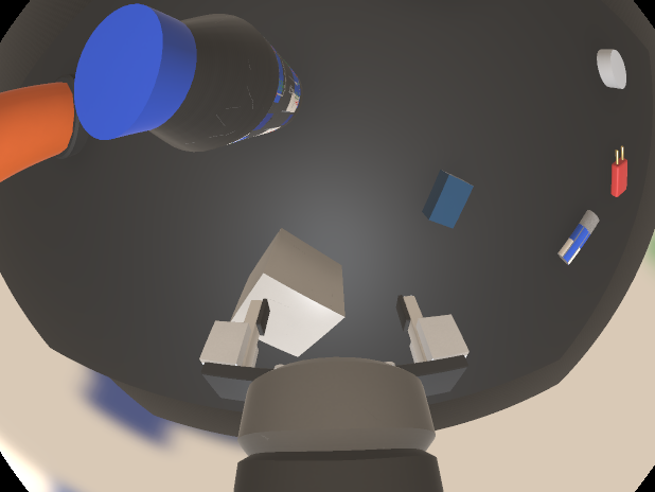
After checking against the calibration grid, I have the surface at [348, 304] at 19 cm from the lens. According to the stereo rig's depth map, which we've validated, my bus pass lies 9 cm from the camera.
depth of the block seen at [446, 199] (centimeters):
13.1
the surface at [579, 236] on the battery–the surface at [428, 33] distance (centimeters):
21.8
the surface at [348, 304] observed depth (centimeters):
19
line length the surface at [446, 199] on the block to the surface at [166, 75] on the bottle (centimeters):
14.3
